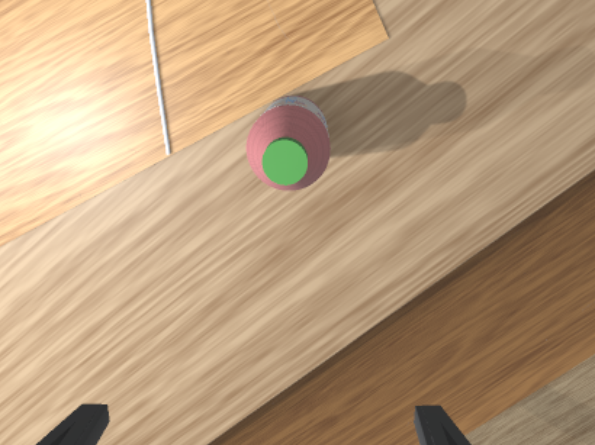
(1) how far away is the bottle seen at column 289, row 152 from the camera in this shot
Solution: 33.7 cm.
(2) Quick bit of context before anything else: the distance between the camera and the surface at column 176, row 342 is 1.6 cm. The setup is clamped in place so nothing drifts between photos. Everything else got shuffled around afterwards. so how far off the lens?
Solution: 1.6 cm can't be right. It looks like about 56.8 cm.
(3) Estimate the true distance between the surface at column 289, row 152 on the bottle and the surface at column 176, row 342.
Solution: 31.9 cm.
